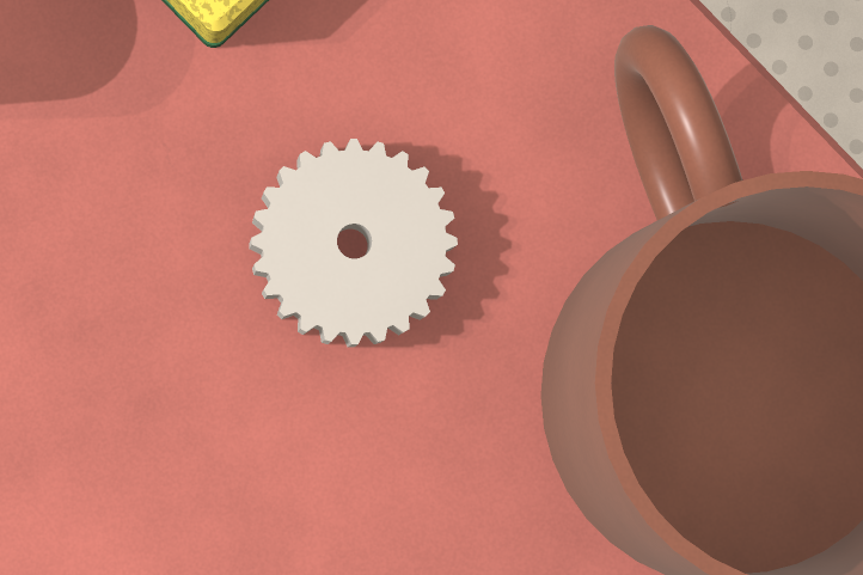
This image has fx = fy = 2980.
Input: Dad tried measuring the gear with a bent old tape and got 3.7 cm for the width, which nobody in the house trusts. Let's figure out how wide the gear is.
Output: 3.9 cm
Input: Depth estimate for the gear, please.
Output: 62.2 cm
